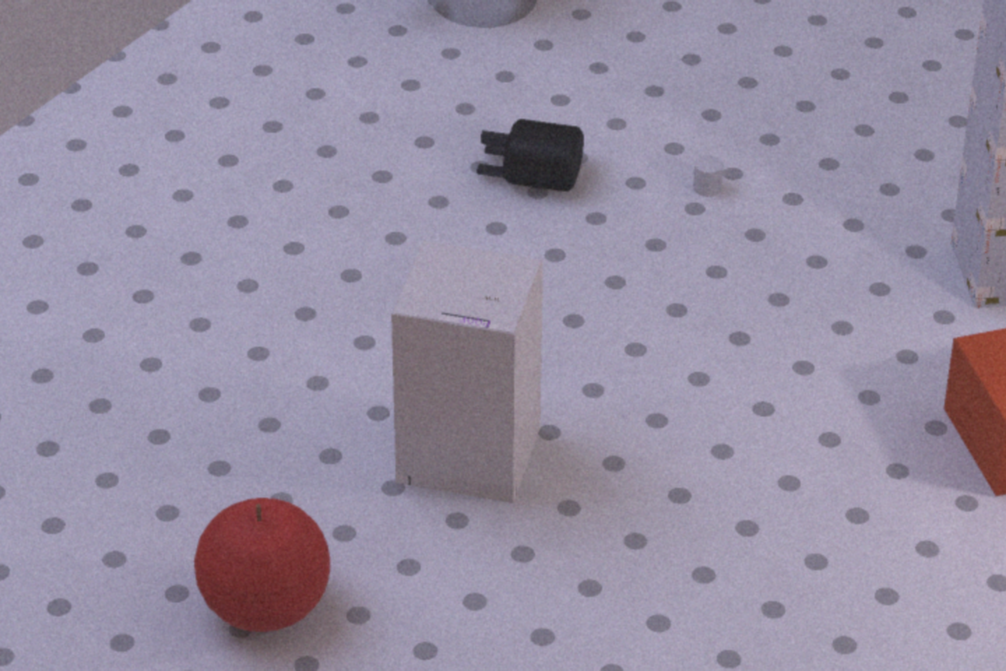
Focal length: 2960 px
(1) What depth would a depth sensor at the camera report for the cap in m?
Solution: 1.86 meters or so.
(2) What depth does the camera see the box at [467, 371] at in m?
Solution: The box at [467, 371] sits about 1.6 meters away.
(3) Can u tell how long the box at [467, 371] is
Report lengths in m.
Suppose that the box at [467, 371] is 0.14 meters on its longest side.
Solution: 0.14 meters end to end.
